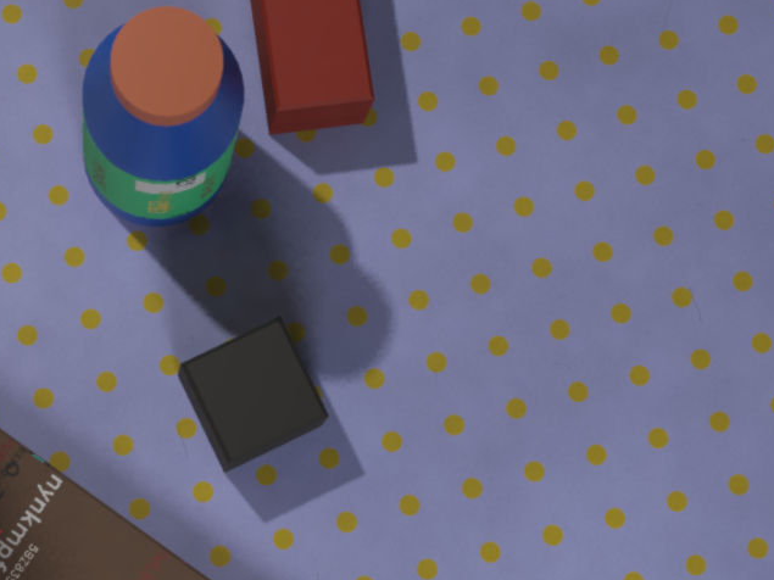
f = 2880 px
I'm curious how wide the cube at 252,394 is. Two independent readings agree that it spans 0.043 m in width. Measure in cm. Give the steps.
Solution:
Actual span ≈ 4.3 cm (your figure)
So the width is 4.3 cm.
